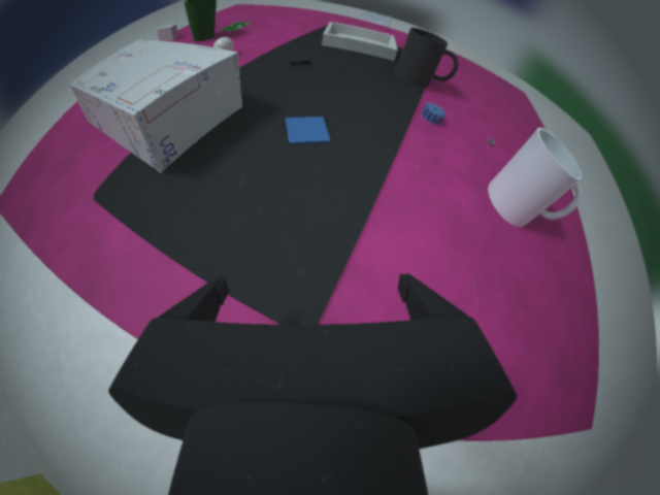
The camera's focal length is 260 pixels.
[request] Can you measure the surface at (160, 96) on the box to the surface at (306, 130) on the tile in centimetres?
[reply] 17.6
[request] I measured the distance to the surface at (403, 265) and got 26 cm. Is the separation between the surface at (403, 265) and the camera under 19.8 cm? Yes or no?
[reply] No.
